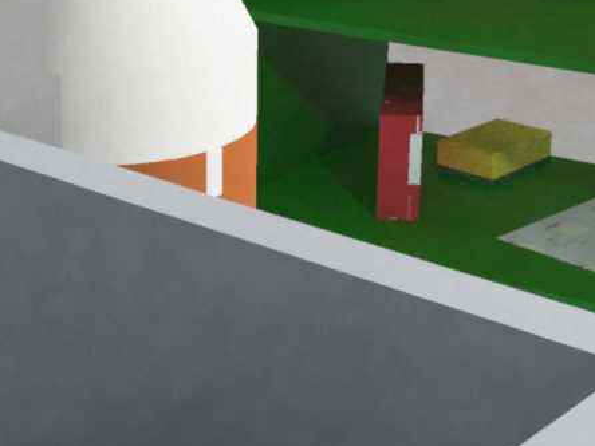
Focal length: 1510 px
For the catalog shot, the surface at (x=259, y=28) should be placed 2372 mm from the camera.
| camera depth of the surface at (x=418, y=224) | 1259 mm |
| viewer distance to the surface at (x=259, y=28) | 1281 mm |
